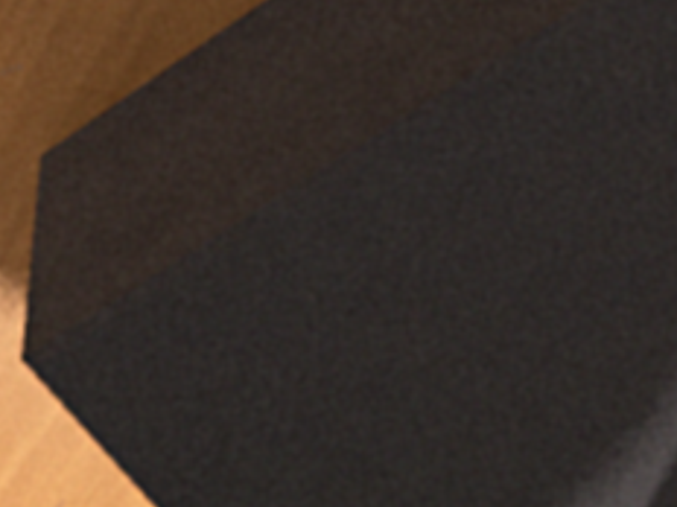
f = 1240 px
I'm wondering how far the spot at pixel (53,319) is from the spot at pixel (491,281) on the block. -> 0.035 metres.
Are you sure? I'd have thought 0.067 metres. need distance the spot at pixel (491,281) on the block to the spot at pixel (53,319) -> 0.035 metres.
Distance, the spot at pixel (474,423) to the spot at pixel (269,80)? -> 0.035 metres.
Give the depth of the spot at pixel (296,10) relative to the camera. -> 0.123 metres.
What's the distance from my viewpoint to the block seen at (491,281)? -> 0.1 metres.
